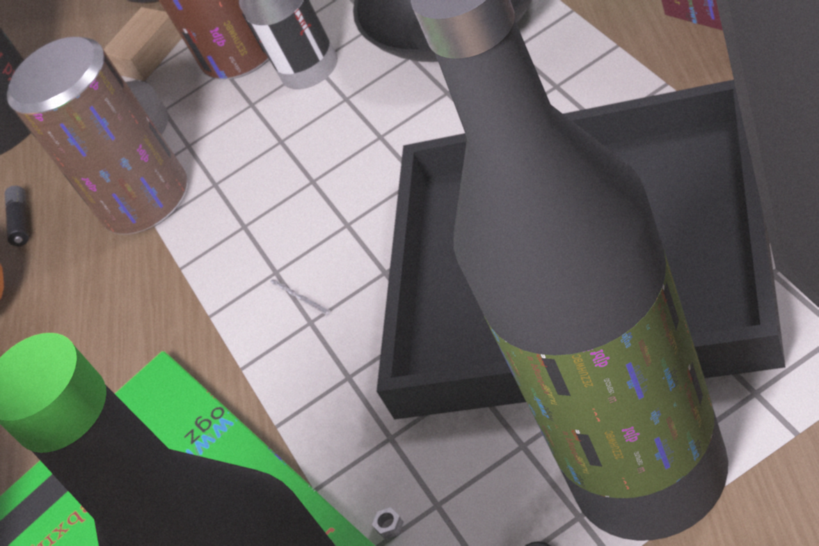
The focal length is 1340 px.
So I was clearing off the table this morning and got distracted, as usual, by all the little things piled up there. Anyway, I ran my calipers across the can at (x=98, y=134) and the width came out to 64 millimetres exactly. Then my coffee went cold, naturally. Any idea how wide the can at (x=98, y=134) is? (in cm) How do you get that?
Real span = 6.4 cm, as given
There's nothing to calculate: the width is 6.4 cm.
